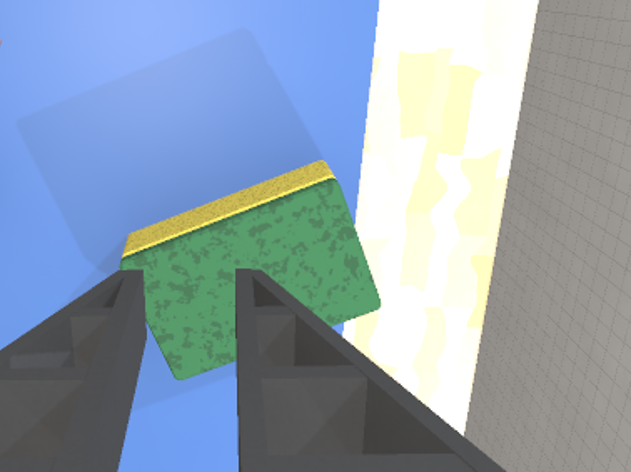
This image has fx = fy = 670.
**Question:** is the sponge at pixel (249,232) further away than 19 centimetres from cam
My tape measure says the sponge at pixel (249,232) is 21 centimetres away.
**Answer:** Yes.

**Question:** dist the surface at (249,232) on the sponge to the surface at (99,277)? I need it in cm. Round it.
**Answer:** 6

